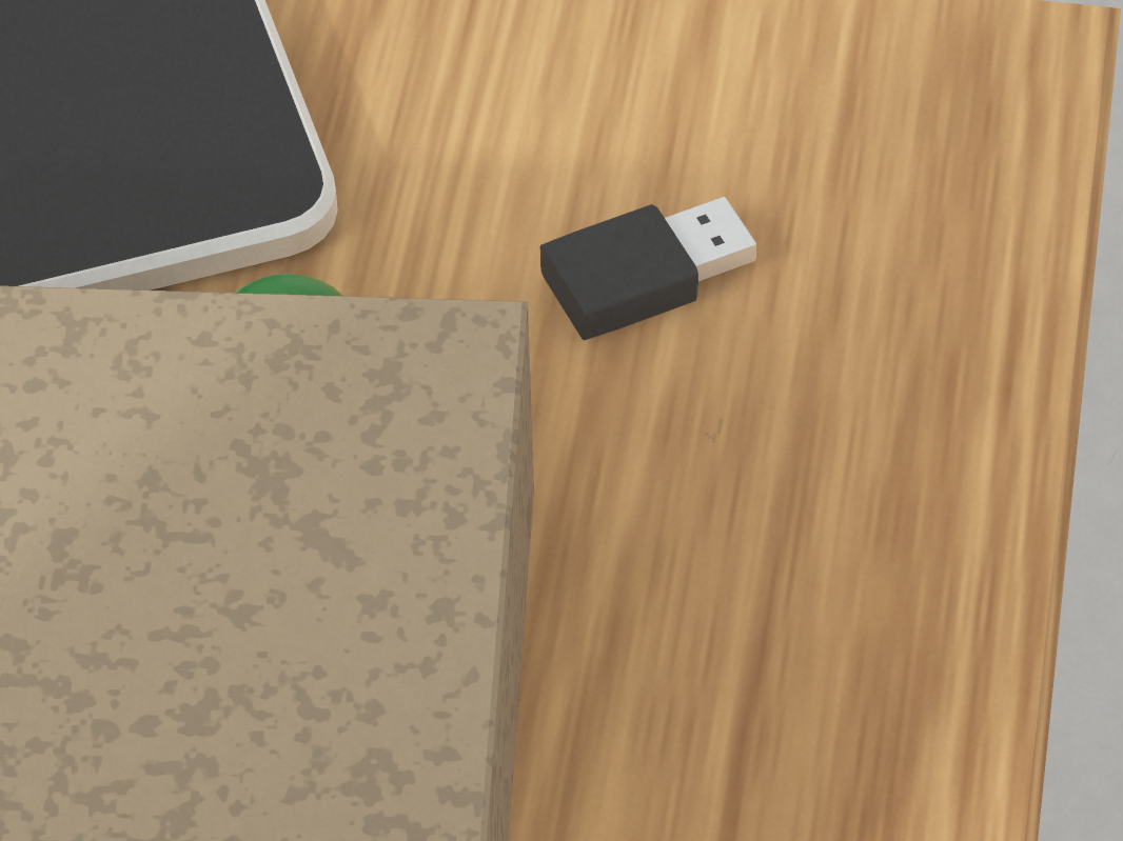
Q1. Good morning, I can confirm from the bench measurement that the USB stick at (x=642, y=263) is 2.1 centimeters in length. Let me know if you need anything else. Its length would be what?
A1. The true length of the USB stick at (x=642, y=263), not its pixel size, is 2.1 centimeters.

